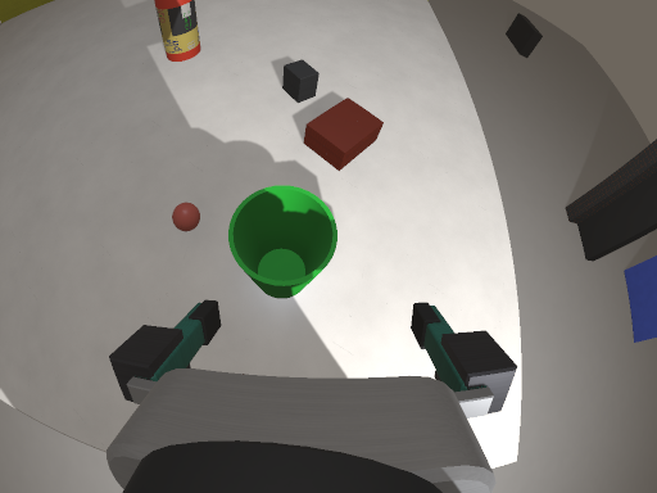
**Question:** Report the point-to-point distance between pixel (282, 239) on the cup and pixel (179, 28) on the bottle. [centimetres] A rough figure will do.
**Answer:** Approx. 33 centimetres.

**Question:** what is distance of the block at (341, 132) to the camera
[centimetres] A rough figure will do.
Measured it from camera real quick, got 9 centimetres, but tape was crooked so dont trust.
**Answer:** Approx. 29 centimetres.

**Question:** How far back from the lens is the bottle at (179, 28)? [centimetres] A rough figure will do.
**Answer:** Approx. 30 centimetres.

